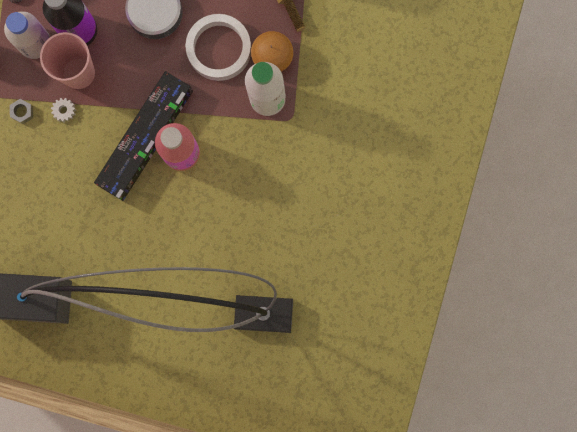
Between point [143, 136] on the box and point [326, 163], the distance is 0.28 m.
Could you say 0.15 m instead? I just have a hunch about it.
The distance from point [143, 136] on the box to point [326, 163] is 0.28 m.
